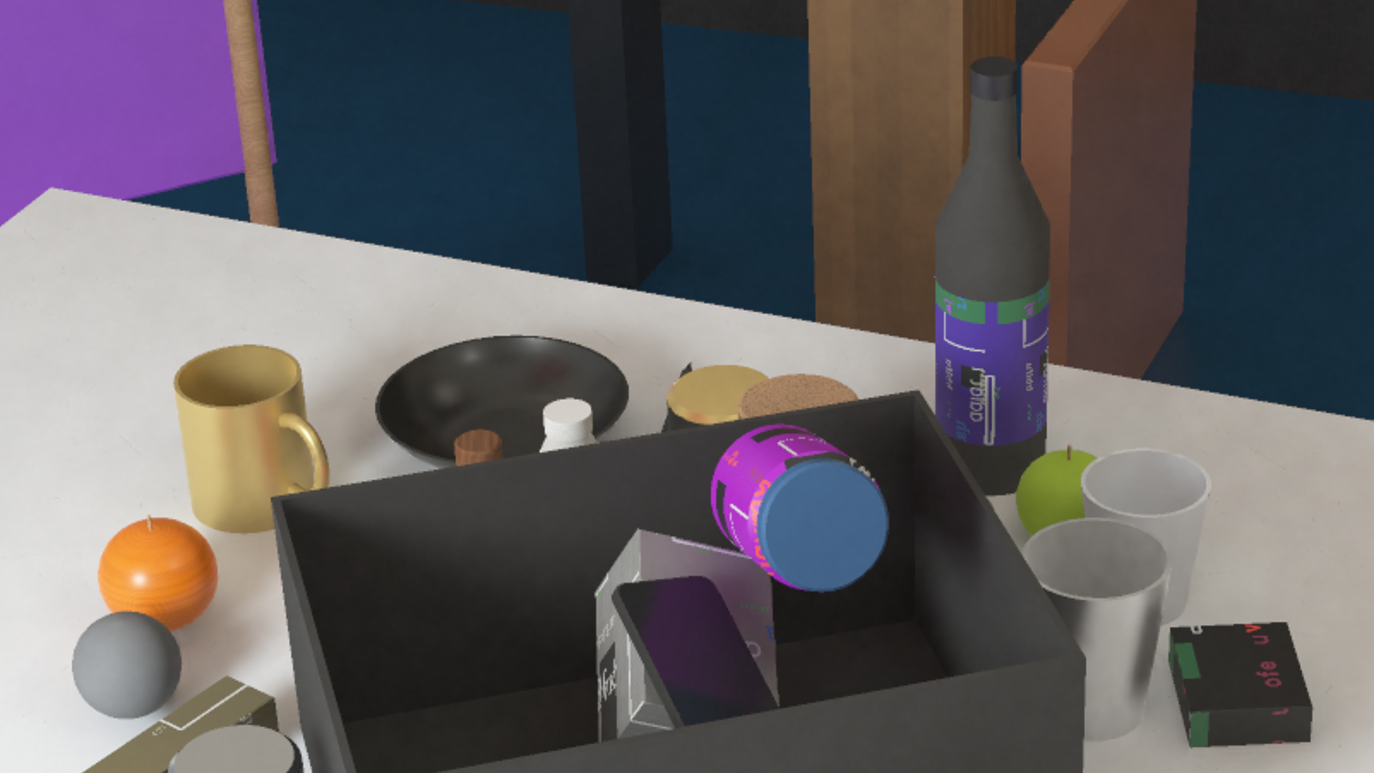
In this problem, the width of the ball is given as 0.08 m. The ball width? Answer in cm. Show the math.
Real size: about 8.0 cm (as stated)
There's nothing to calculate: the width is 8.0 cm.
